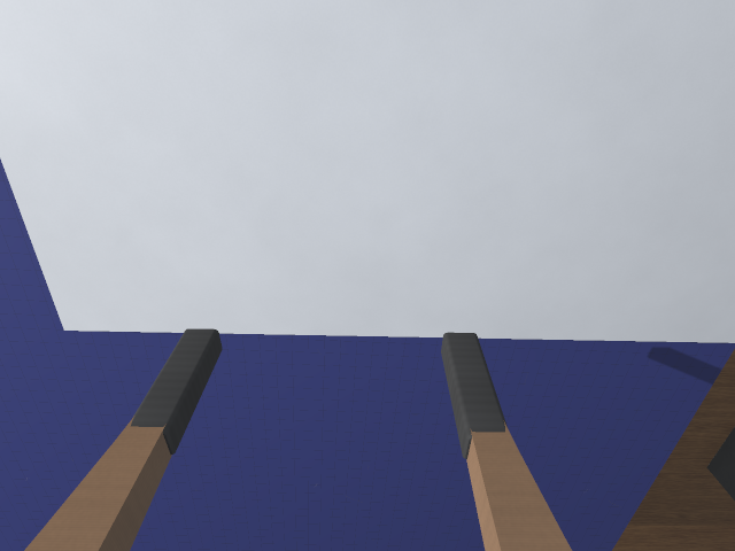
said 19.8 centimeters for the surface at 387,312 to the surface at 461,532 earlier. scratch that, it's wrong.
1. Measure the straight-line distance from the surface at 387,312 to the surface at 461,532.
23.3 centimeters
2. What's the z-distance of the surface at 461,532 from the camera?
35.3 centimeters
